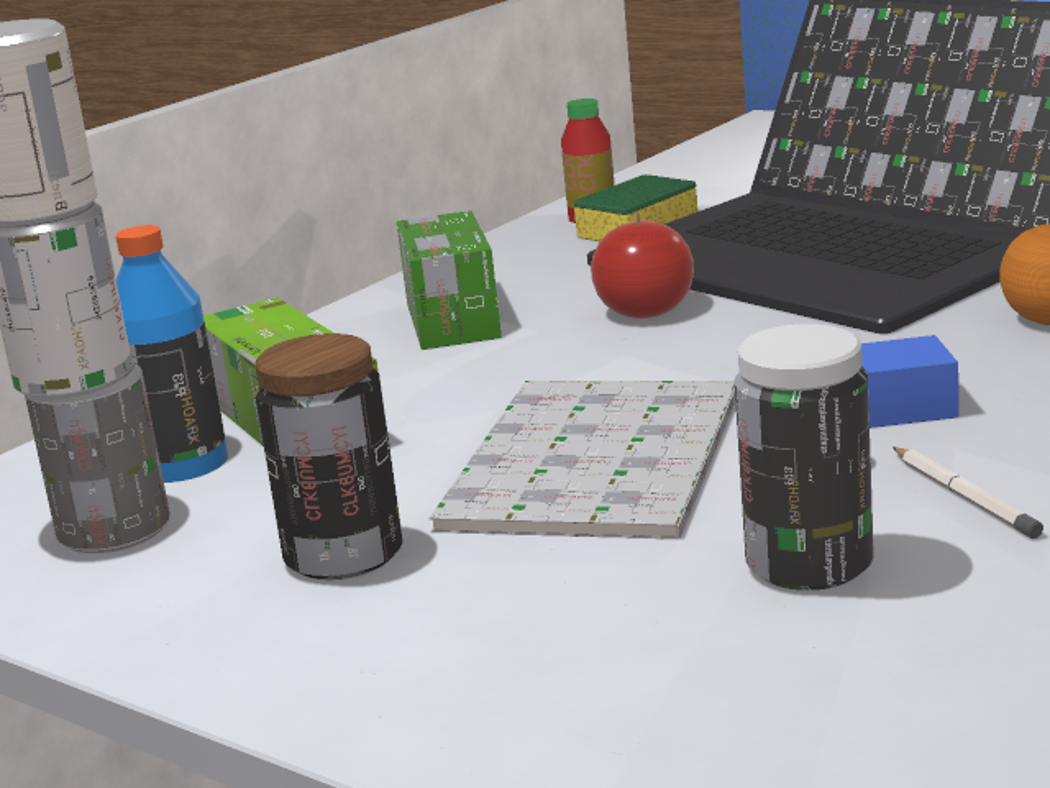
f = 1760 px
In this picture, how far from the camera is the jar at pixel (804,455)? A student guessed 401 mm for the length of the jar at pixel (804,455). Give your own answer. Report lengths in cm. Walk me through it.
Physical span ≈ 14.7 cm
Endpoints: (797, 325), (813, 589)
Span in pixels = √((813 - 797)² + (589 - 325)²) = 264 px
Distance = focal length · physical span / span in pixels = 1760 · 14.7 / 264 = 98.0 cm
